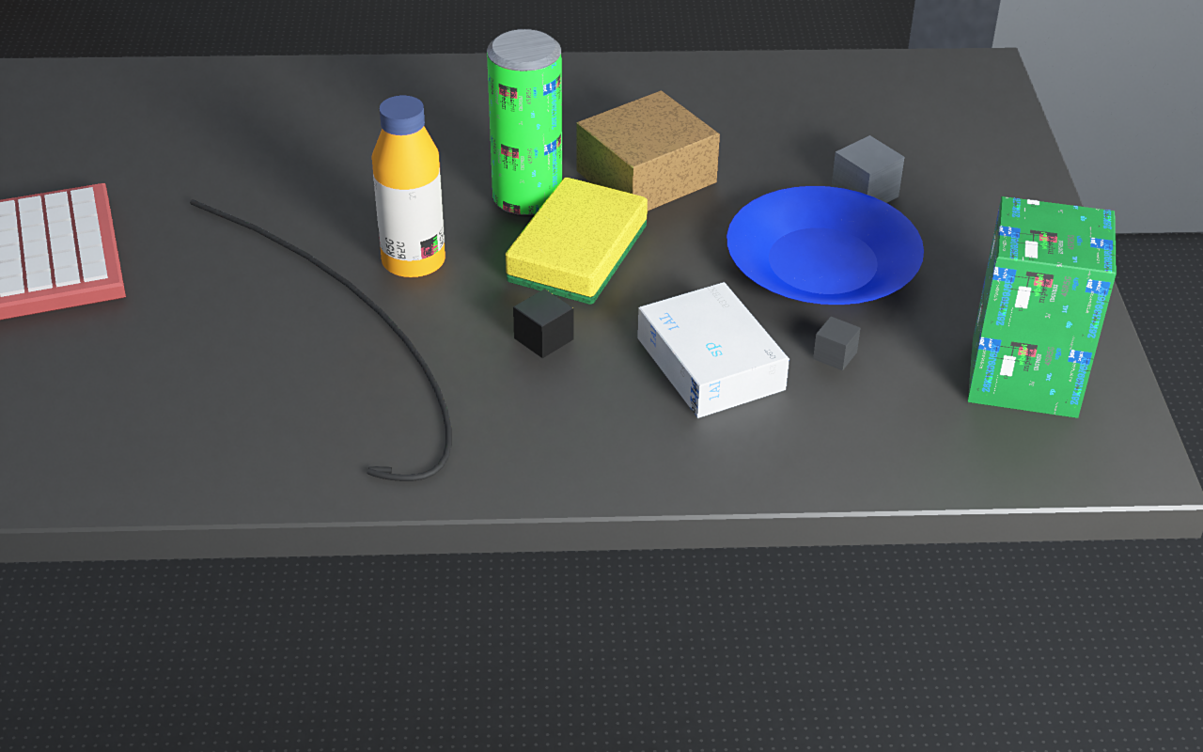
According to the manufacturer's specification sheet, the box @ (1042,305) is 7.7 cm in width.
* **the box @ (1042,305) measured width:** 7.7 cm
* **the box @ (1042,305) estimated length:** 13.7 cm
